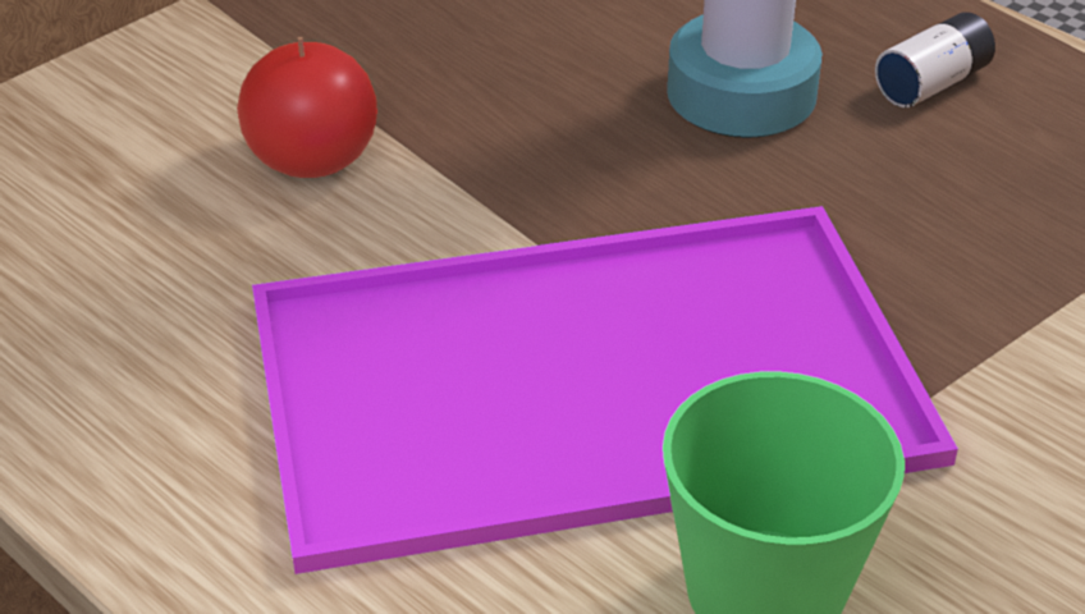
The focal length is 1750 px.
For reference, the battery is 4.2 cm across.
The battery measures 4.2 cm across.
